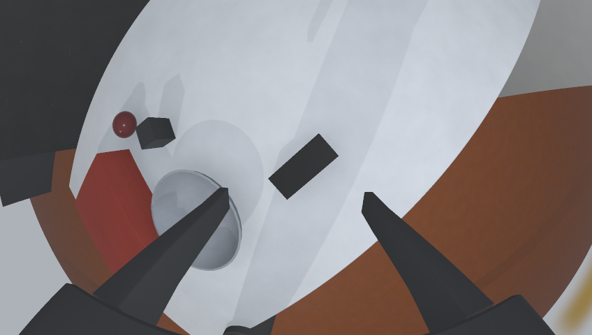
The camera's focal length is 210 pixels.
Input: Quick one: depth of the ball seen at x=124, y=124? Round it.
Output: 0.24 m
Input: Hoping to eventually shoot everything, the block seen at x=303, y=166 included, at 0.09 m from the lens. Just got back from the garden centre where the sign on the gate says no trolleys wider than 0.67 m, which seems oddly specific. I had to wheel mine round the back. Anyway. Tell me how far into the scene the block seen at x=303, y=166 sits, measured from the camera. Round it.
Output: 0.23 m
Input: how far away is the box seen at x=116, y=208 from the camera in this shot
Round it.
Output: 0.22 m
